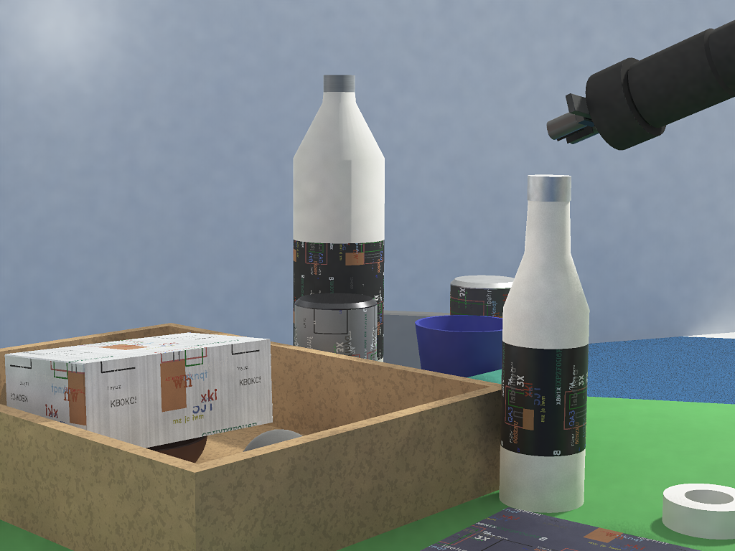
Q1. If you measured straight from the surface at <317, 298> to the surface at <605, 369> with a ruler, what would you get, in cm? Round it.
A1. around 364 centimeters

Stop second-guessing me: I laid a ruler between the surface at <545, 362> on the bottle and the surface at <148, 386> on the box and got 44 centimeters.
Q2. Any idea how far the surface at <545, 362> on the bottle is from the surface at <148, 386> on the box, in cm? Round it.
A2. 44 centimeters

